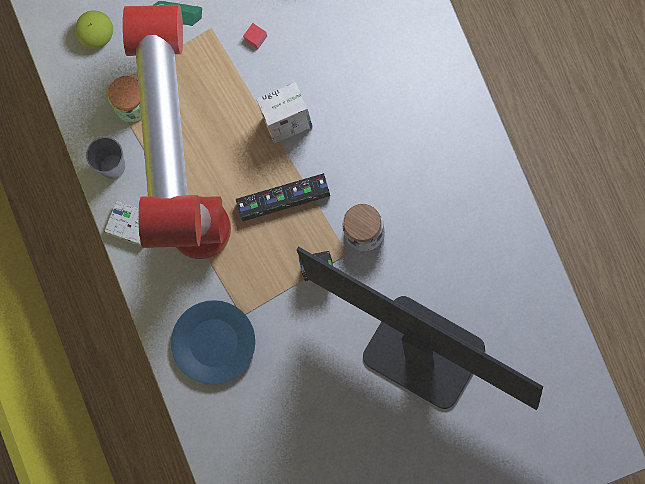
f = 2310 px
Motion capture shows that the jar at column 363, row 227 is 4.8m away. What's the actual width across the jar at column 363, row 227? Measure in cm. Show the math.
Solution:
Distance ~ 480.0 cm (given)
Endpoints: (343, 231), (382, 223)
Span in the image = sqrt((382 - 343)**2 + (231 - 223)**2) = 40 px
Physical span = distance * span in the image / focal length = 480.0 * 40 / 2310 = 8.3 cm
